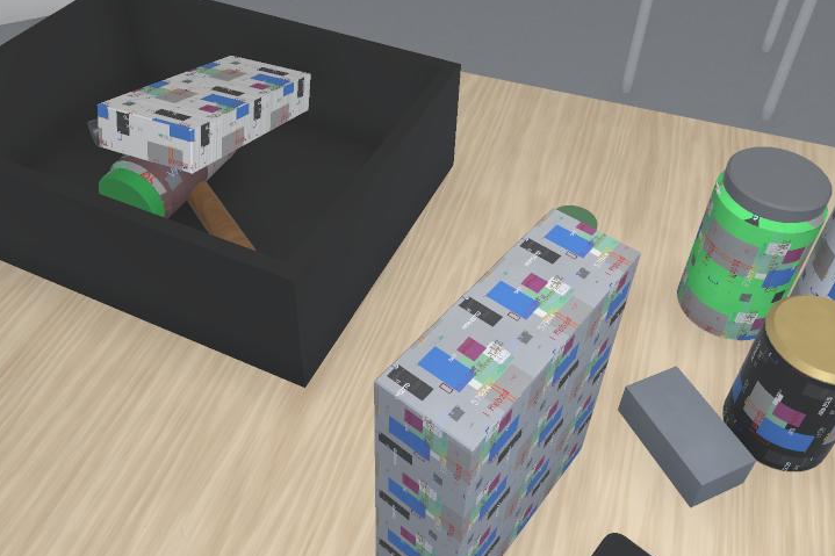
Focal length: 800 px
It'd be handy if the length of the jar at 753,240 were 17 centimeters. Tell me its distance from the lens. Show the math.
Actual span ≈ 15.5 cm
Edge pixels: (706, 329), (794, 153)
Span in pixels = sqrt((794 - 706)^2 + (329 - 153)^2) = 197 px
Distance = focal length * actual span / span in pixels = 800 * 15.5 / 197 = 62.9 cm
